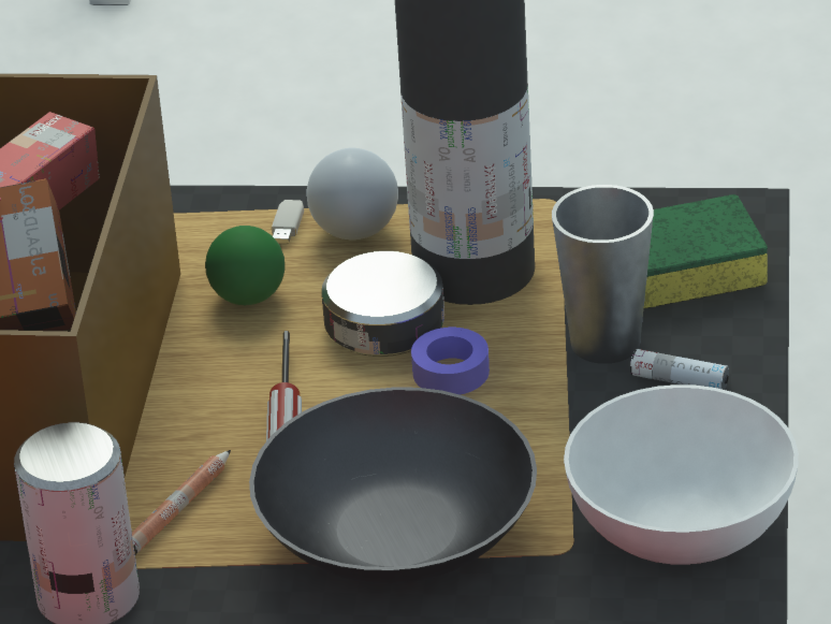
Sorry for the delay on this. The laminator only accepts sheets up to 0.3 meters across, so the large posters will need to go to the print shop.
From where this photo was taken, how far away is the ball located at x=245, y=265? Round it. About 2.3 meters.
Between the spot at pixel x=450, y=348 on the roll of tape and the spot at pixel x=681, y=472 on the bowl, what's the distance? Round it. I'd say 0.2 meters.
